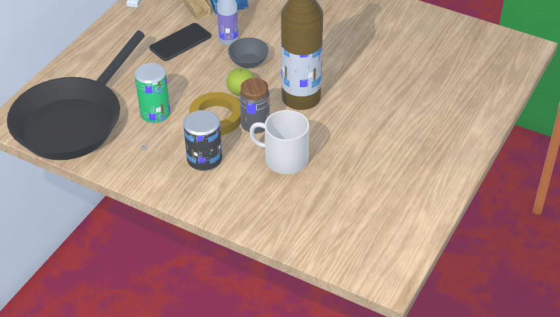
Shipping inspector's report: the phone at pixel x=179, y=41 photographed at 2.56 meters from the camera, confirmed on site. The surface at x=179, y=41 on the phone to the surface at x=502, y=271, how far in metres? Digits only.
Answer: 1.37
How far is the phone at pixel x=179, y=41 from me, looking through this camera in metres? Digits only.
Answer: 2.56
